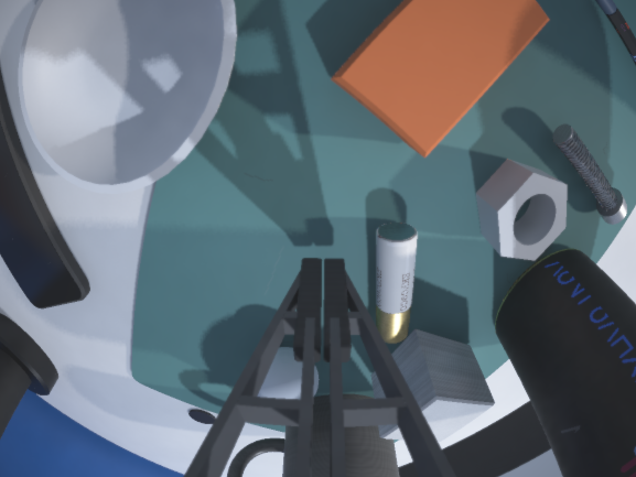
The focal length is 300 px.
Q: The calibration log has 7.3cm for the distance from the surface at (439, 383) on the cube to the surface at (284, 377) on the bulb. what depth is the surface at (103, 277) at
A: 14.1cm.
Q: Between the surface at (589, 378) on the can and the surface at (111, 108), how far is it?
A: 21.5cm.
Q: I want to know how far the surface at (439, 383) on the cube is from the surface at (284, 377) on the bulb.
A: 7.3cm.
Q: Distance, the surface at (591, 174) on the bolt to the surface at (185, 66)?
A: 17.2cm.
